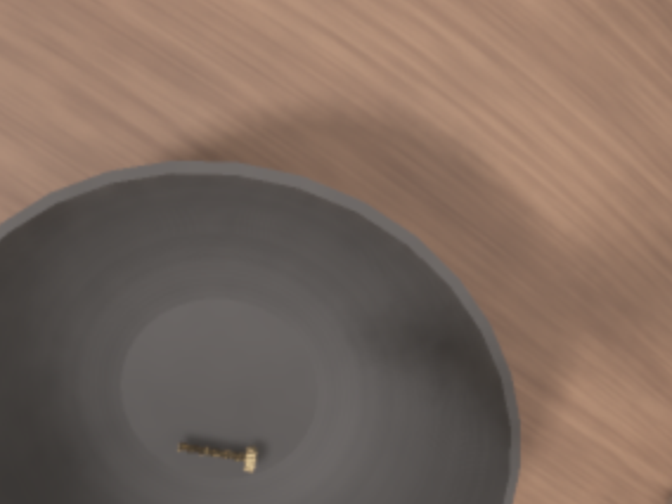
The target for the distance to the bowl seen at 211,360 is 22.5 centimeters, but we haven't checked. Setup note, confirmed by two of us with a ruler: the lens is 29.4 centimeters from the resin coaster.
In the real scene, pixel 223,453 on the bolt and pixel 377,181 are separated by 11.2 centimeters, point to point.
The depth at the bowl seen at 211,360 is 24.1 centimeters.
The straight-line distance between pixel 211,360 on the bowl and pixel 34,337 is 6.3 centimeters.
